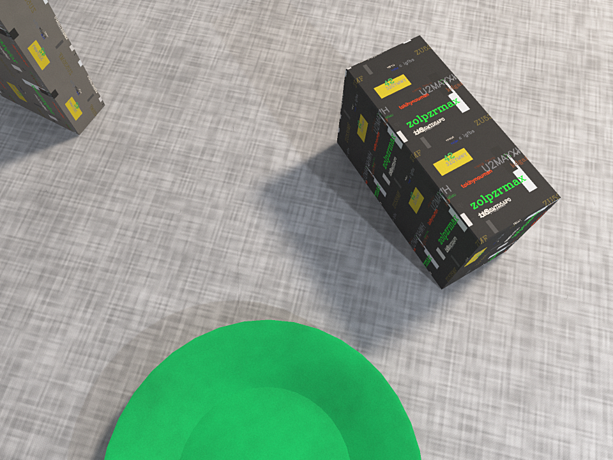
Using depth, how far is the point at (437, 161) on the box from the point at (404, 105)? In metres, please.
0.048 m
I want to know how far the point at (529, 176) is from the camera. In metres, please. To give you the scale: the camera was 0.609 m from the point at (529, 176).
0.609 m
